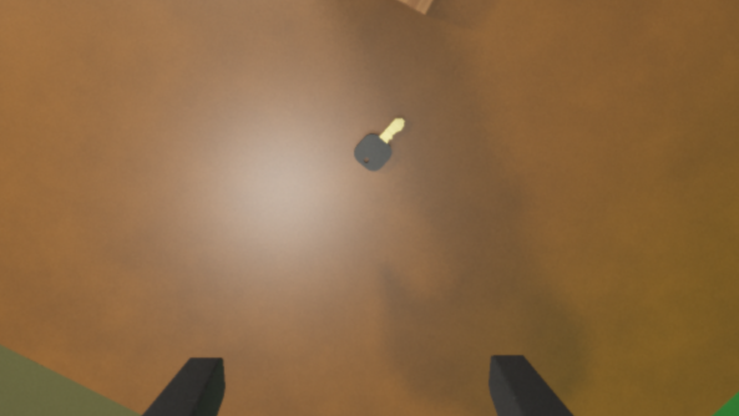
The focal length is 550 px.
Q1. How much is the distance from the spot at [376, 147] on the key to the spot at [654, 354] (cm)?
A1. I'd say 29.9 cm.

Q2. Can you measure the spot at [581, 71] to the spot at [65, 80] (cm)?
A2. Around 34.8 cm.

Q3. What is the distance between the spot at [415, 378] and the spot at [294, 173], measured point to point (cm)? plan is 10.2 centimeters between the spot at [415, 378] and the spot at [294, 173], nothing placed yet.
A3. Around 20.2 cm, point to point.

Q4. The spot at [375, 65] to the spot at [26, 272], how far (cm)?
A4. Looks like 29.9 cm.

